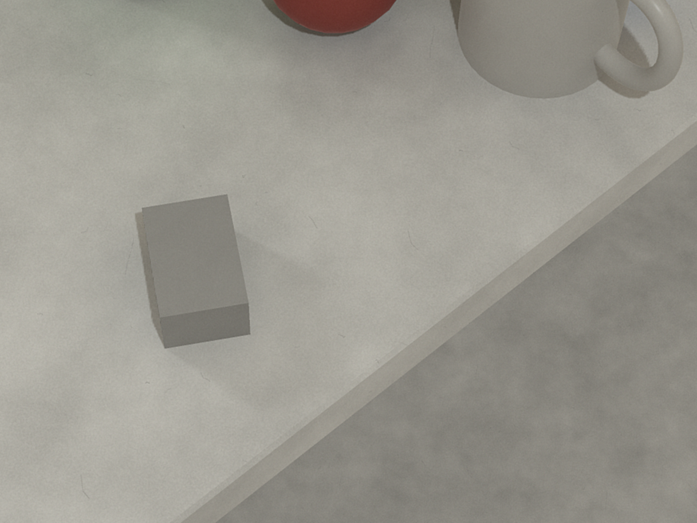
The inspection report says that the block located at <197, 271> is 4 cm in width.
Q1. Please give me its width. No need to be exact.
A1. It's 4 cm.

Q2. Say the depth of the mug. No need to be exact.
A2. Depth: 79 cm.

